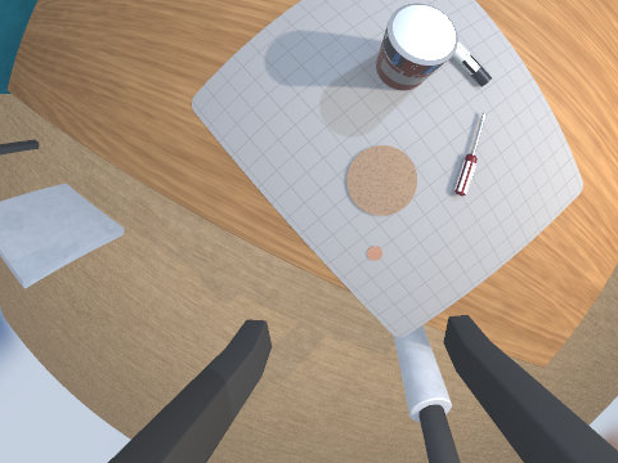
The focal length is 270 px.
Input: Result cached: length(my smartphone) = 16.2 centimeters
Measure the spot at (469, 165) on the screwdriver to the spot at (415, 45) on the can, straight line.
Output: 18.1 centimeters or so.
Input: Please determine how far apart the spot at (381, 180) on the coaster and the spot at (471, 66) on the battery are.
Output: Approximately 19.8 centimeters.
